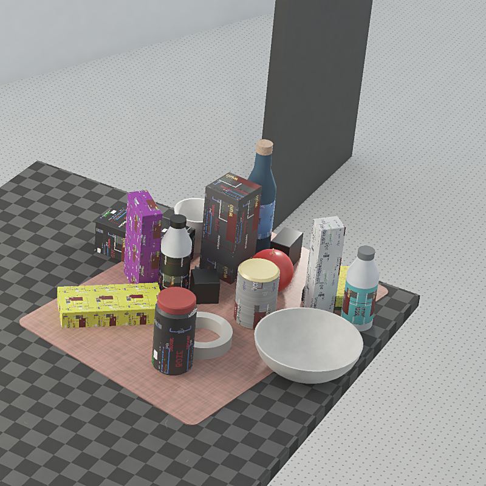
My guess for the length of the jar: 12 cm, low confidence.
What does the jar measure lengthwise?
Estimated 15 cm.

